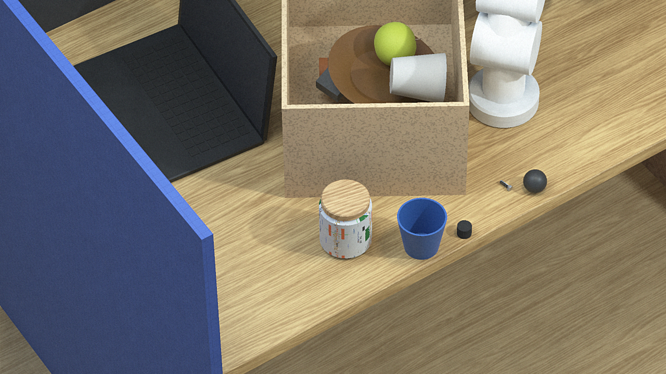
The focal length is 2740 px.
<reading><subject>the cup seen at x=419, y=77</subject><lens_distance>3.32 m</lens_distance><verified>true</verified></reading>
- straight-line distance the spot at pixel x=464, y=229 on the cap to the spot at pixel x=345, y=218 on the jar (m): 0.16
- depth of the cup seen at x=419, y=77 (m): 3.32
